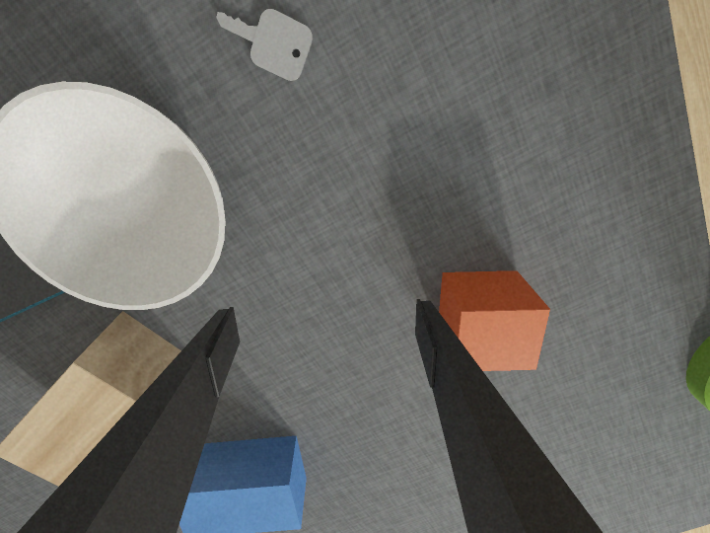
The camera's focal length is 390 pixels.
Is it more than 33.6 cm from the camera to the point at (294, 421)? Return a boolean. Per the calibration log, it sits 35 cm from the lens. true
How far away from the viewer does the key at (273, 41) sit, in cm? Relative to the camera, the key at (273, 41) sits at a depth of 21.9 cm.
